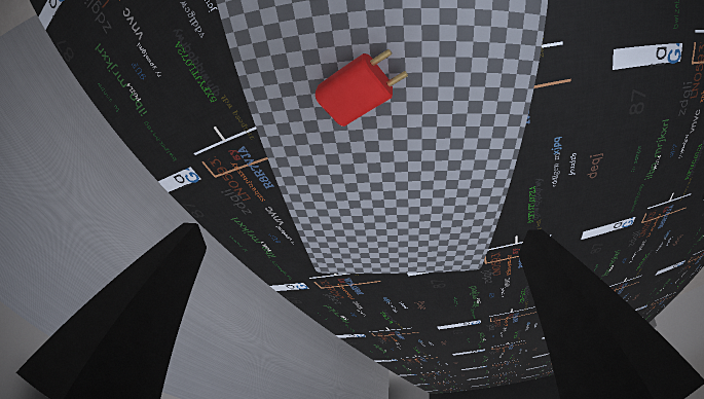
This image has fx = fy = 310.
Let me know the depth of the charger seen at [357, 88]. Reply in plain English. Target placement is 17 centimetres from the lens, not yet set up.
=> Approximately 19.1 centimetres.
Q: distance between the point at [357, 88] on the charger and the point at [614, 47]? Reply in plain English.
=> Around 20.4 centimetres, point to point.
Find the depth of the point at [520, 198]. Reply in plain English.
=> Around 28.5 centimetres.
